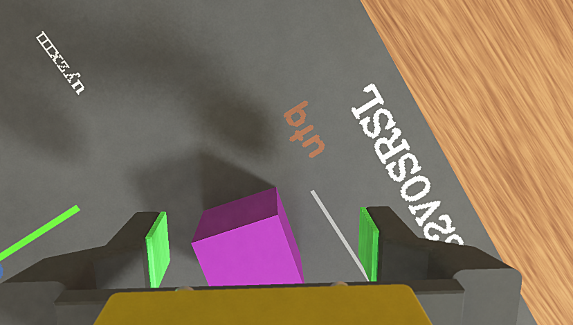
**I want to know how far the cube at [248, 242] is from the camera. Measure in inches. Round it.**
7 inches

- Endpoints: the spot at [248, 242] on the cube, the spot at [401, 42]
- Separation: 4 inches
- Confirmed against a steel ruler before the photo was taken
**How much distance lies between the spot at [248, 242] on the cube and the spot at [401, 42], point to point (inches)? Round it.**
4 inches

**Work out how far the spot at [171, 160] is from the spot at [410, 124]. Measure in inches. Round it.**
4 inches

